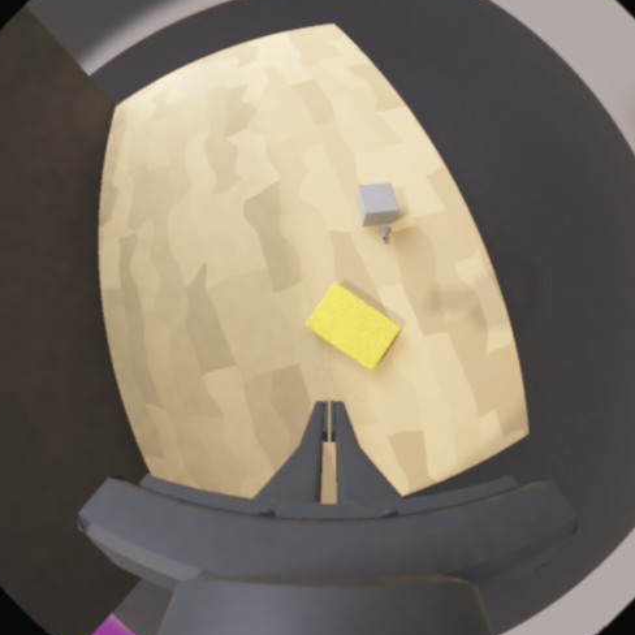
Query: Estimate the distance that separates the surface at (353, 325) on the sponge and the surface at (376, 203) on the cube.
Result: 16.3 cm
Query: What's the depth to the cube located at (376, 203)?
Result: 31.8 cm
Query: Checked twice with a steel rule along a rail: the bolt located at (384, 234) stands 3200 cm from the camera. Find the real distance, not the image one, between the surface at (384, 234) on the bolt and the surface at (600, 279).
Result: 208.5 cm
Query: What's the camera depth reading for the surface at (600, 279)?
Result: 109.9 cm
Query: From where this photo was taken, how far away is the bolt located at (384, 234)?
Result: Roughly 35.1 cm. The 3200 cm figure must have the wrong number or unit.
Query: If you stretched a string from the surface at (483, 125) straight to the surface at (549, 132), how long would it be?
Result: 81.8 cm
